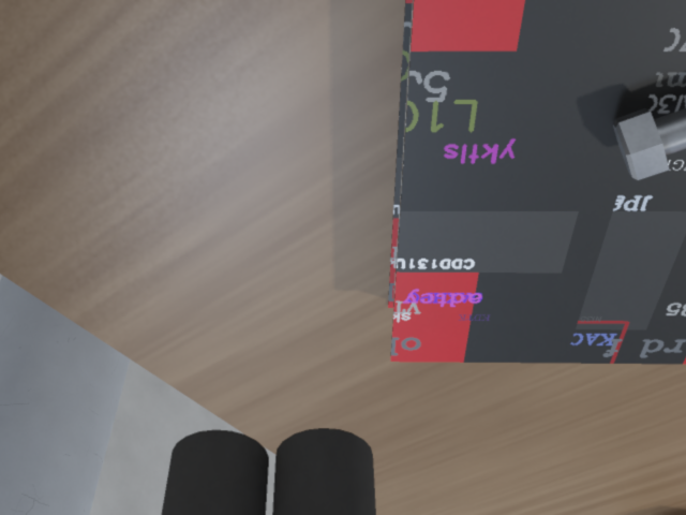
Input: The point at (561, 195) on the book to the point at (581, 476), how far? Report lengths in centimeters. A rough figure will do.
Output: 17 cm
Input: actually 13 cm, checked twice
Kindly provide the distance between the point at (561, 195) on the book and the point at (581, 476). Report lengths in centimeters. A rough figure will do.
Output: 13 cm
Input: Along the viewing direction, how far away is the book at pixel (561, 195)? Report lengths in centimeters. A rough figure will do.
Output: 14 cm
